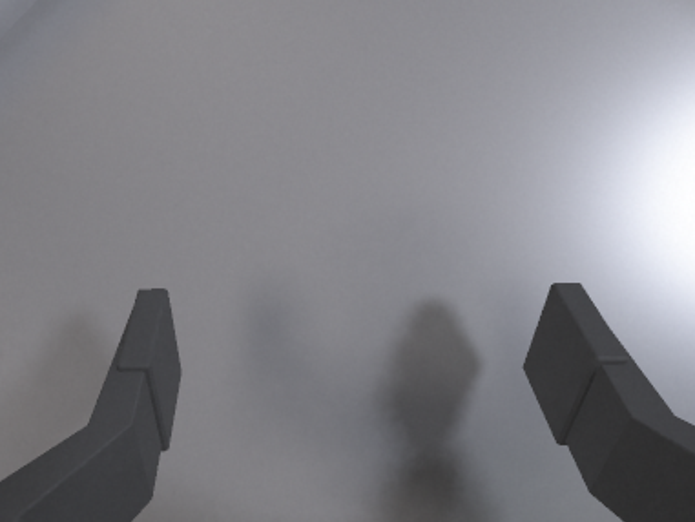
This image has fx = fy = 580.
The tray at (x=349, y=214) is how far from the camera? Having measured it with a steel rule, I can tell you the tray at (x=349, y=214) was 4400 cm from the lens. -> 4400 cm can't be right. It looks like about 14.7 cm.
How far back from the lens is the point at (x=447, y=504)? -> 14.4 cm.
